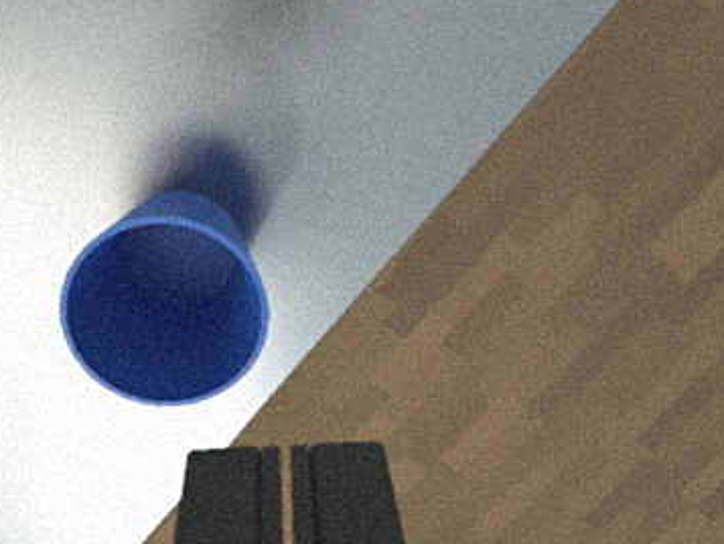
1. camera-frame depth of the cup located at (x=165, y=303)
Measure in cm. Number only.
43
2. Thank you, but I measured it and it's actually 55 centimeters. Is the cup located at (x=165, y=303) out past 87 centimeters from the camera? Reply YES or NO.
NO.
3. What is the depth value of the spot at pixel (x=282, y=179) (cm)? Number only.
54
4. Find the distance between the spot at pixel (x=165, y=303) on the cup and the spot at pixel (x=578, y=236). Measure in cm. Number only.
135
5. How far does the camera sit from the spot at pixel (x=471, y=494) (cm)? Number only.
197
